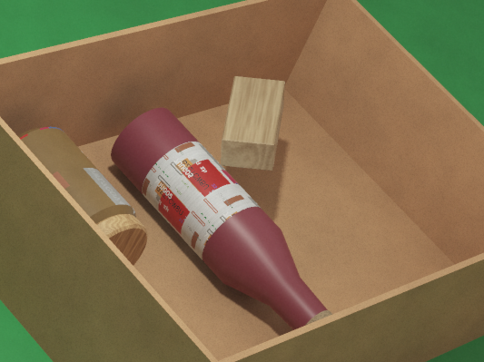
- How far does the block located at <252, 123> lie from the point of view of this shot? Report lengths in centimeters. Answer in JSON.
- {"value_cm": 162}
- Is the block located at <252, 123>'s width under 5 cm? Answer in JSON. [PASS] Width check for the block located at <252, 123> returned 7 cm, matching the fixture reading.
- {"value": false}
